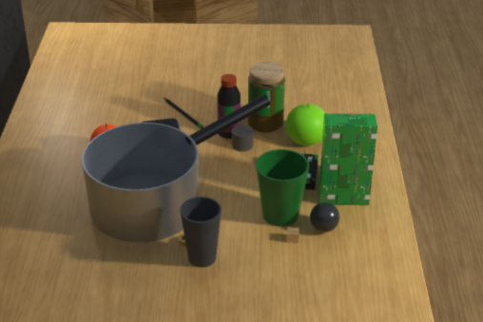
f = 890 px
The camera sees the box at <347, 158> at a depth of 5 ft.
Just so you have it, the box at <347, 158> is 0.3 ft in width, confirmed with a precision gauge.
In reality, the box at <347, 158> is 0.3 ft wide.
